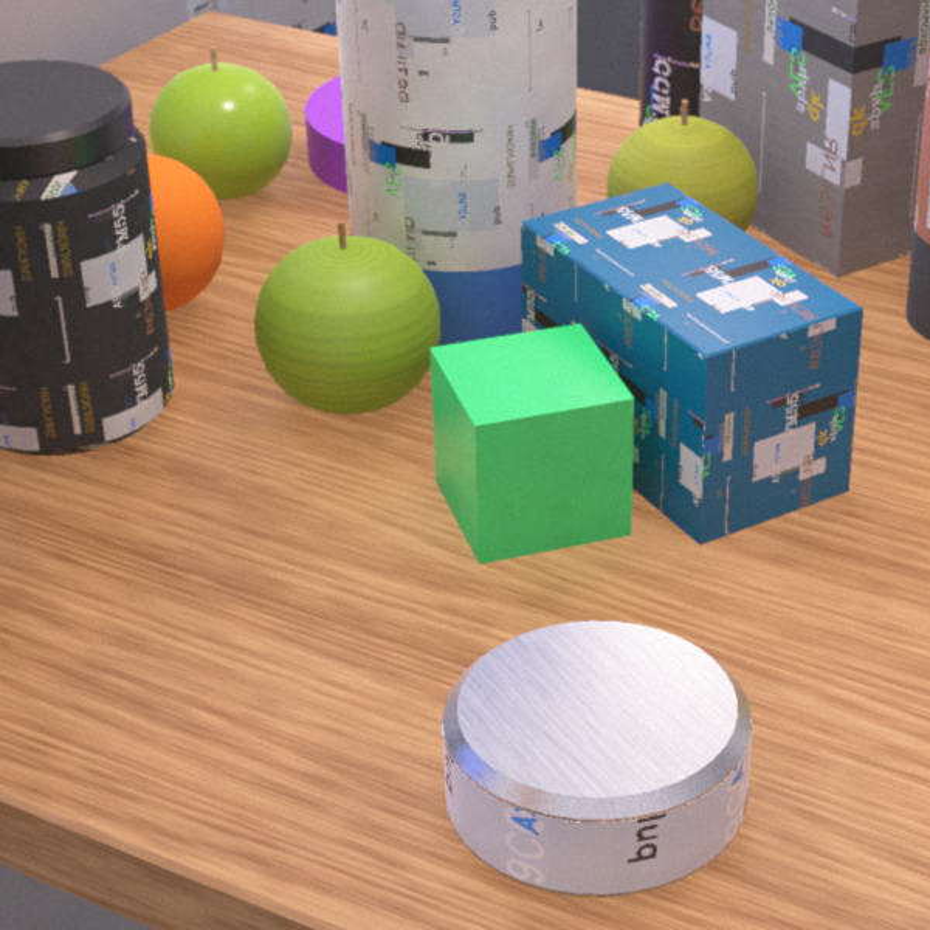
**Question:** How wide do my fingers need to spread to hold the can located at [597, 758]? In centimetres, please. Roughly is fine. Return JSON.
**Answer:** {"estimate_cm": 8}

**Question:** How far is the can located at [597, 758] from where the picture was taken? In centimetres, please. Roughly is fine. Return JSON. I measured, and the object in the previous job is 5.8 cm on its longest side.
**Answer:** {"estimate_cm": 56}

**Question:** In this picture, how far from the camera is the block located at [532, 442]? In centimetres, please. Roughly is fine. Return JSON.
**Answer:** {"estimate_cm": 68}

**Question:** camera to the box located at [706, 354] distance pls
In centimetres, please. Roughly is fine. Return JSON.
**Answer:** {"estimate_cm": 67}

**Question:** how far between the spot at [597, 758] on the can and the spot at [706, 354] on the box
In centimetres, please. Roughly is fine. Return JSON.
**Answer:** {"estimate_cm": 16}

